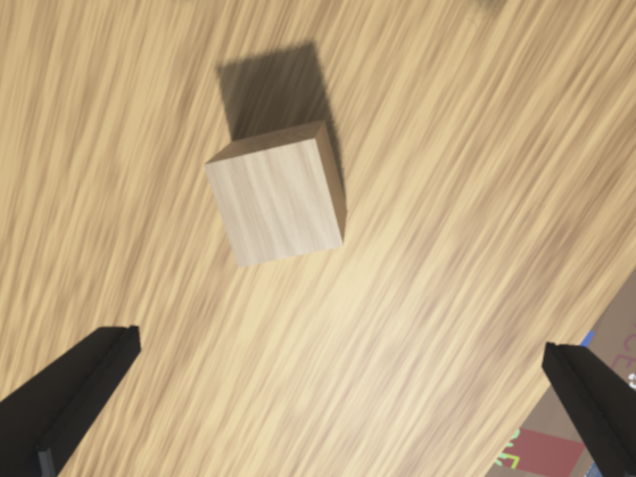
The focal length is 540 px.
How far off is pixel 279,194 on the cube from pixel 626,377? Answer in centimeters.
Around 16.4 centimetres.
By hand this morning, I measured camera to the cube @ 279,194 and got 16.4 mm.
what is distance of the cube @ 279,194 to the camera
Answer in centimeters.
16.4 mm can't be right. It looks like about 16.4 centimetres.
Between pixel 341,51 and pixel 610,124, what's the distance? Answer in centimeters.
Just about 9.5 centimetres.
